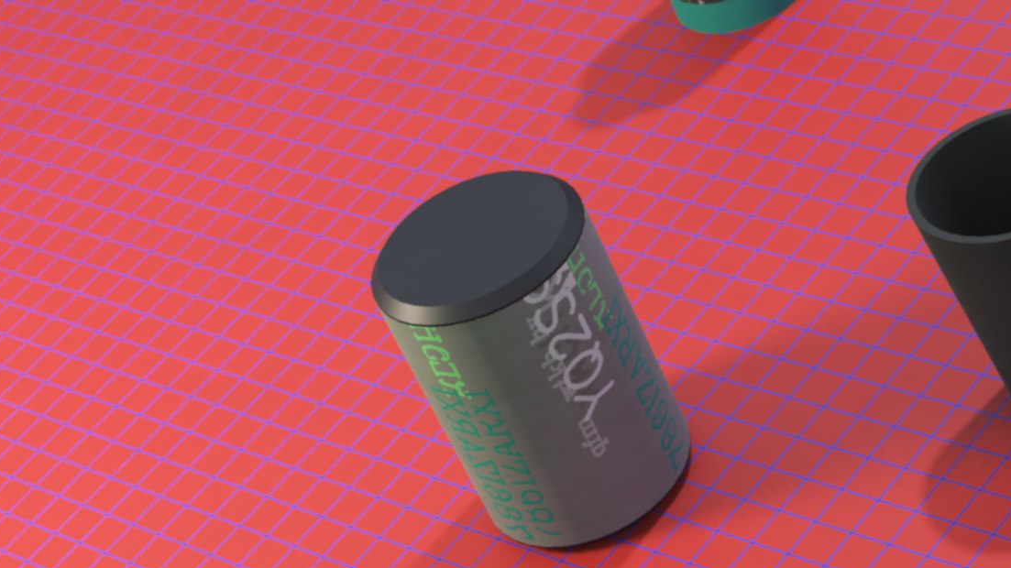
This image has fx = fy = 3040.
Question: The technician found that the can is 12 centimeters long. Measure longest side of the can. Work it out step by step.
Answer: Real size ~ 12.0 cm (your figure)
There's nothing to calculate: the length is 12.0 cm.
